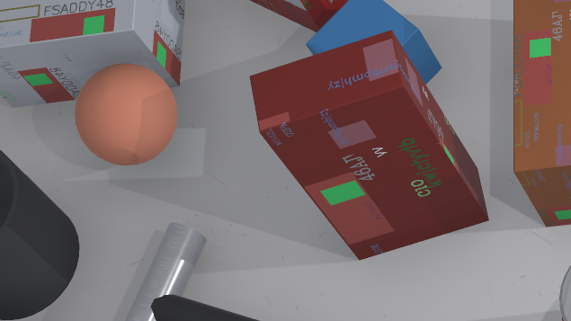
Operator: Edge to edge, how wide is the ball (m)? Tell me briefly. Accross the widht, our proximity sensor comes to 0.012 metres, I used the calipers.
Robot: The width across the ball works out to 0.07 metres.
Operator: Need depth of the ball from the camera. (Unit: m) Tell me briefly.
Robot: The range from the camera to the ball is 1.54 metres.
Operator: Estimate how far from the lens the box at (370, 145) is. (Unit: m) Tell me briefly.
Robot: Measured from the camera, the box at (370, 145) is 1.39 metres away.
